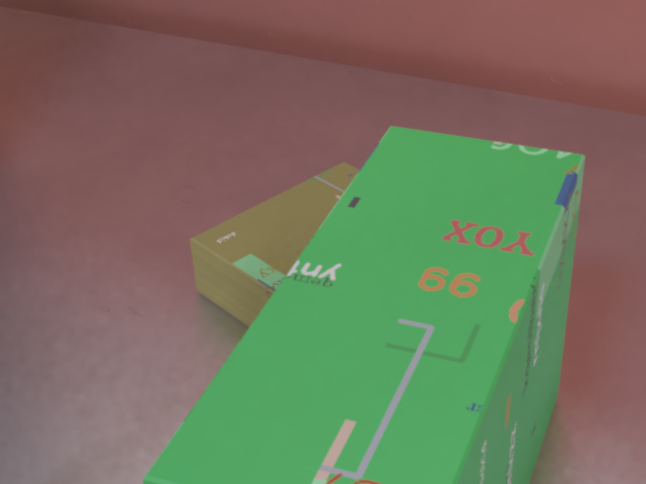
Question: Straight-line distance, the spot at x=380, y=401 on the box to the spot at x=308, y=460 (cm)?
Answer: 2.4 cm

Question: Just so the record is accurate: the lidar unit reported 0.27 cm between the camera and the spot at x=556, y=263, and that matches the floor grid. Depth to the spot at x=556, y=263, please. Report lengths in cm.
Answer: I think there's been a mix-up: it looks like 31.4 cm, not 0.27 cm.

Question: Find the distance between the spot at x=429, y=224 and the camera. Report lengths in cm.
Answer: 30.5 cm

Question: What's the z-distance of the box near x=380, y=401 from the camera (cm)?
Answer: 24.5 cm

